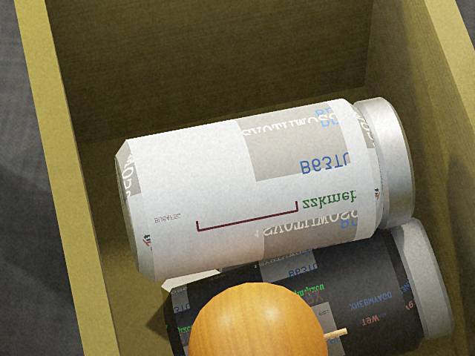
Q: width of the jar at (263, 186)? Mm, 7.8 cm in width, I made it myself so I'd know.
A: 7.8 cm
